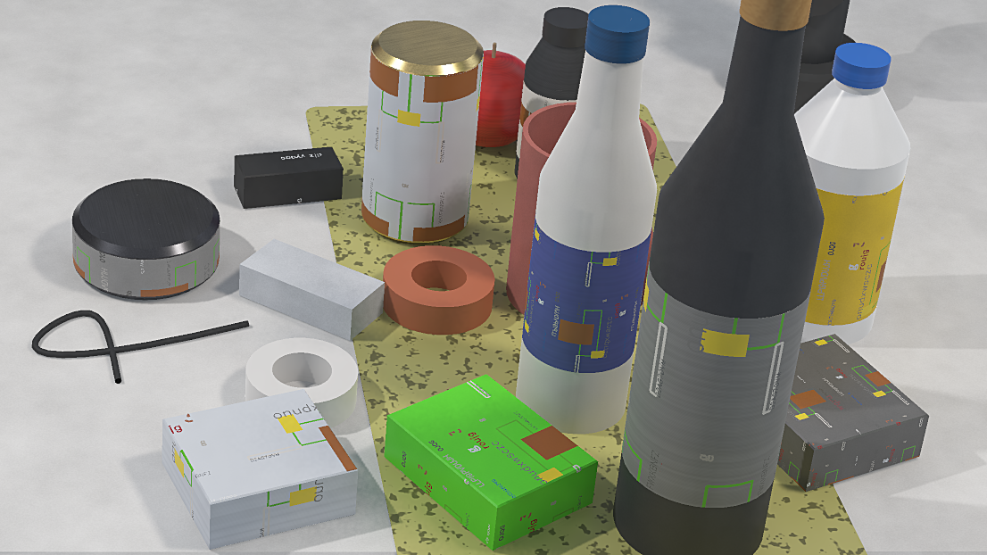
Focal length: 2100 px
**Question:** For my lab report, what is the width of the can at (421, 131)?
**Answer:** Around 6 cm.

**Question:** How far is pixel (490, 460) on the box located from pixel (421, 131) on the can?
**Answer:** Around 25 cm.

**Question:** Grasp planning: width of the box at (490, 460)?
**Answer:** Around 9 cm.

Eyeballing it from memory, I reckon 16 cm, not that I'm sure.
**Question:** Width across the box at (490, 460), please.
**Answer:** Around 9 cm.

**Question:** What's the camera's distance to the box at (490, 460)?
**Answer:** Around 105 cm.

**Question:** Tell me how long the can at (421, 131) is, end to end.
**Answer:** Around 13 cm.

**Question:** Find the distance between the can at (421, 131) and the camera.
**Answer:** Around 122 cm.

